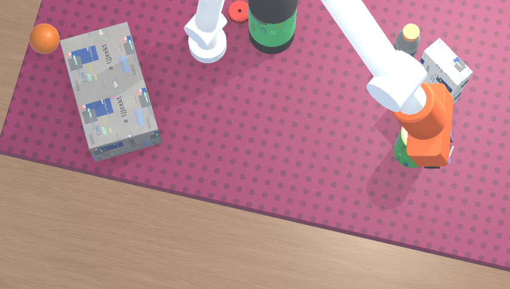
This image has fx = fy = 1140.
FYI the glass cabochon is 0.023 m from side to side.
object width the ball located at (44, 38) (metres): 0.06
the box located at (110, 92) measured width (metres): 0.13
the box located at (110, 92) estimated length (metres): 0.23
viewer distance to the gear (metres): 2.17
